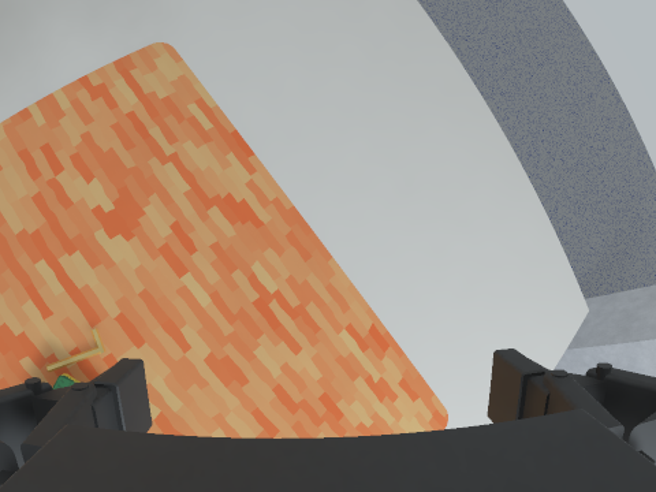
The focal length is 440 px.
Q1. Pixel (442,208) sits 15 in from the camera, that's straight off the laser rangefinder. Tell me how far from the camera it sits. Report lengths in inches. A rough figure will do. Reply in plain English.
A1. In camera coordinates, pixel (442,208) has a depth of 15 in.

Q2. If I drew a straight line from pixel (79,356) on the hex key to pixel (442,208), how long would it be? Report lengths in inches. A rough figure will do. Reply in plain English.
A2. Measured in 3D, the distance from pixel (79,356) on the hex key to pixel (442,208) is 12 in.

